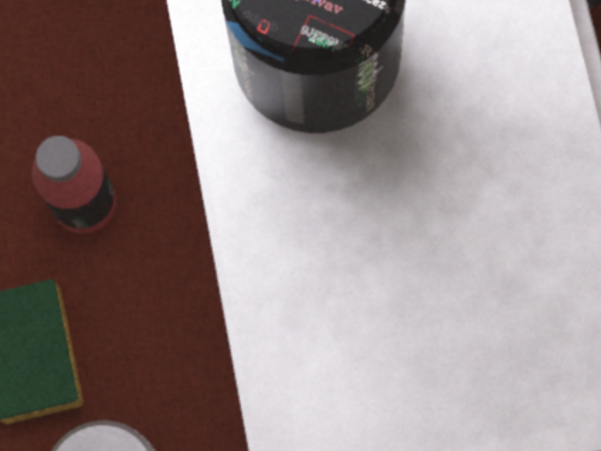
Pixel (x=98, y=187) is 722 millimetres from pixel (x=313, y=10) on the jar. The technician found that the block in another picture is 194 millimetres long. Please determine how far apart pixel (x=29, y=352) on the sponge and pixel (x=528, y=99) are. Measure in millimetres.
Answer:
734
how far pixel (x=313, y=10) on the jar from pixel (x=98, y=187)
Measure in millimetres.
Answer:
722
